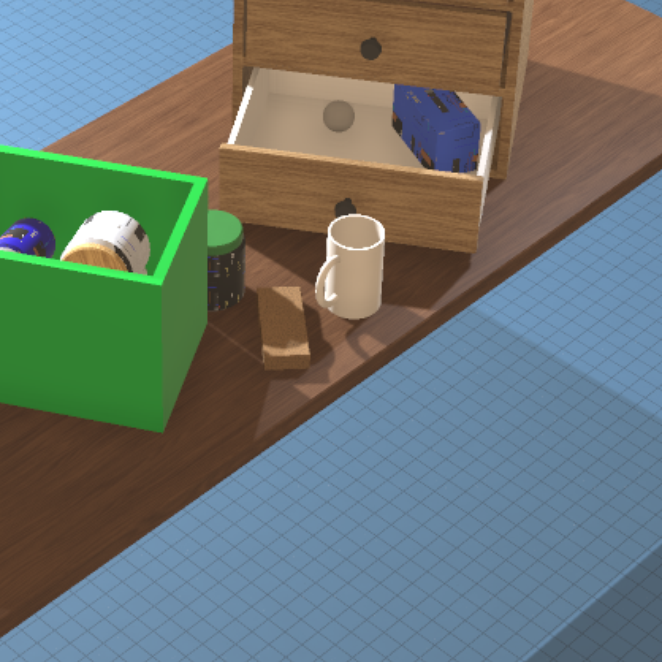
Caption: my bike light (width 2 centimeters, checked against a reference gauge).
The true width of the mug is 7 centimeters.
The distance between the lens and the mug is 271 centimeters.
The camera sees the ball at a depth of 301 centimeters.
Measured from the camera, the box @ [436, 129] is 291 centimeters away.
